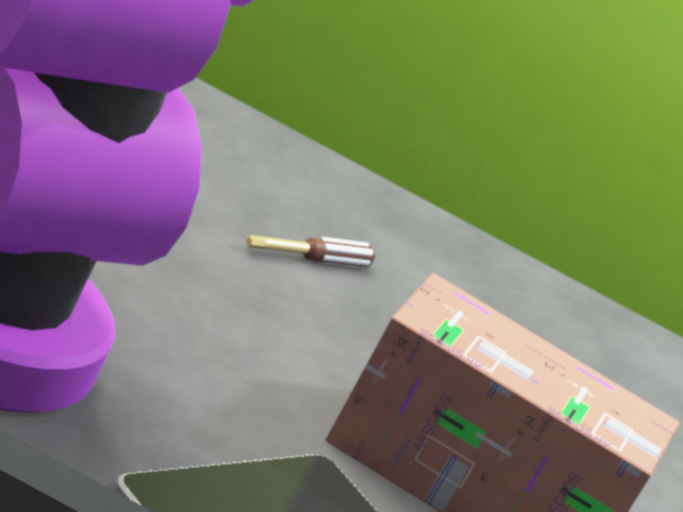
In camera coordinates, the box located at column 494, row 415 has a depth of 1324 millimetres.
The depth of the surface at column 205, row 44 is 1169 millimetres.
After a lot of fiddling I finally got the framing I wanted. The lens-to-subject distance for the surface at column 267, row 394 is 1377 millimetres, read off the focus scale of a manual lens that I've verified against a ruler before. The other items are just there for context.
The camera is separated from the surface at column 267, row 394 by 1377 millimetres.
